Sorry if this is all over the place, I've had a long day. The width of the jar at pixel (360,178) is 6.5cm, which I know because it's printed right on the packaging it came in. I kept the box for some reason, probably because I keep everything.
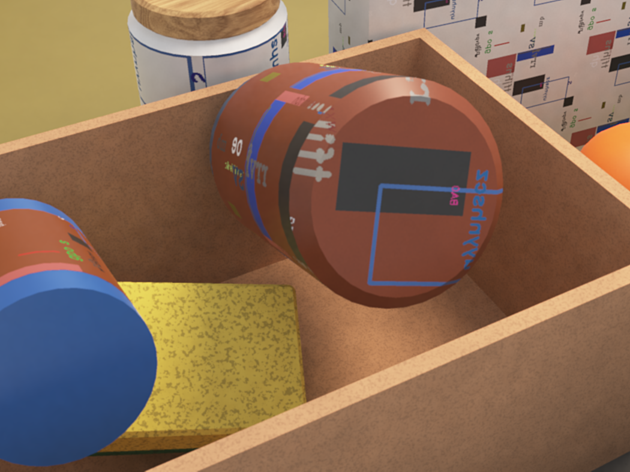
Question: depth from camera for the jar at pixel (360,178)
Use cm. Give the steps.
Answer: Actual size = 6.5 cm (as stated)
Endpoints: (291, 261), (426, 80)
Apparent size = sqrt((426 - 291)**2 + (261 - 80)**2) = 226 px
Focal length ~ 960 px
Depth = focal length * actual size / apparent size = 960 * 6.5 / 226 = 27.6 cm
